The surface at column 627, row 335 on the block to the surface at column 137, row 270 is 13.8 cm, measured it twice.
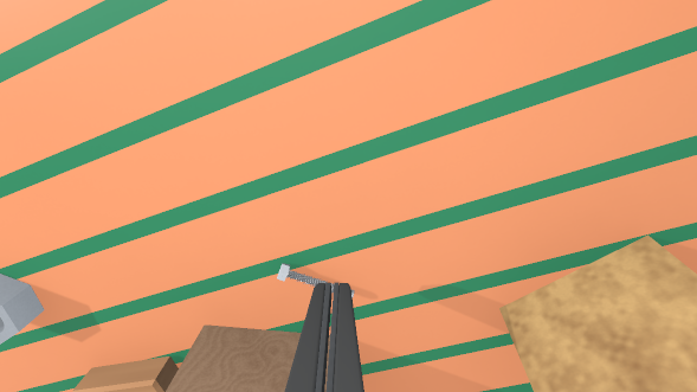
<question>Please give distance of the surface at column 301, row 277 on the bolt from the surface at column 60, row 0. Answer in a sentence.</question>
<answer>It comes to 9.1 cm.</answer>
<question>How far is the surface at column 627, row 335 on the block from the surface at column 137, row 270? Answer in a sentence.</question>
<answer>I'll go with the given 13.8 cm.</answer>
